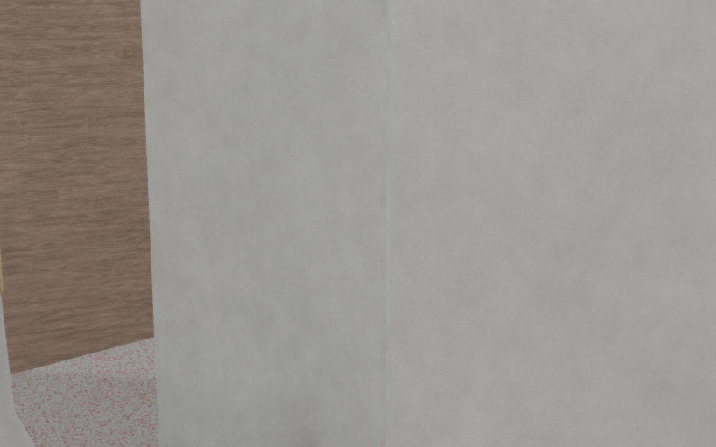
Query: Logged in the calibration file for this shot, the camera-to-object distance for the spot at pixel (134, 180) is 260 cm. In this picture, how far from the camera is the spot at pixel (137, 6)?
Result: 253.7 cm
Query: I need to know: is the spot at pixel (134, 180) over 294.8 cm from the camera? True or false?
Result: false
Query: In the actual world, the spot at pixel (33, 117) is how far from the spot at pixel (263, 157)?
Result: 203.1 cm
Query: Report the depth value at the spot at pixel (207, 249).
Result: 61.1 cm
